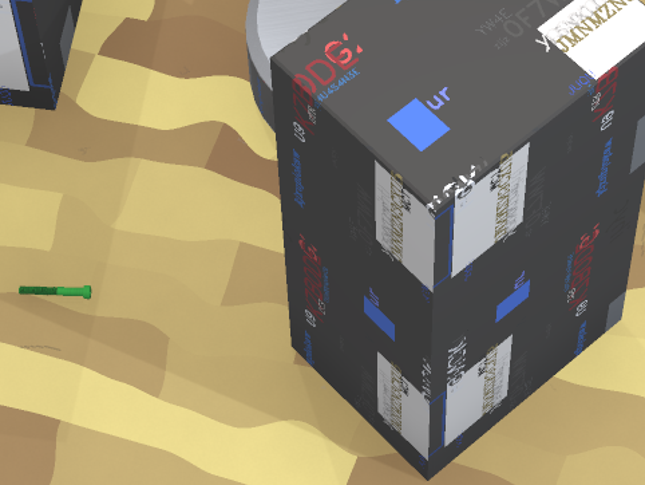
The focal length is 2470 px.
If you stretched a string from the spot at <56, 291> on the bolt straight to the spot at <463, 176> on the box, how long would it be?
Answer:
8.6 in
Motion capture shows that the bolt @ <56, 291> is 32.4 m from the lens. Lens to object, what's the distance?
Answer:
Roughly 32.4 in. The 32.4 m figure must have the wrong number or unit.
